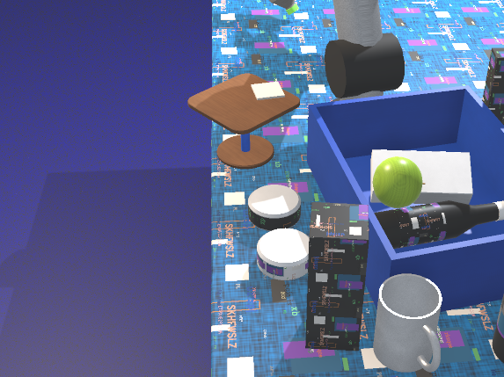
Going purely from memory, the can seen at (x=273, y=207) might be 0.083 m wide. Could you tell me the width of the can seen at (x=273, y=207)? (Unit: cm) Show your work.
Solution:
Depth ≈ 120.7 cm
Edges: (248, 207), (300, 207)
Apparent size = 300 - 248 = 52 px
Focal length ≈ 760 px
Actual size = depth × apparent size / focal length = 120.7 × 52 / 760 = 8.3 cm
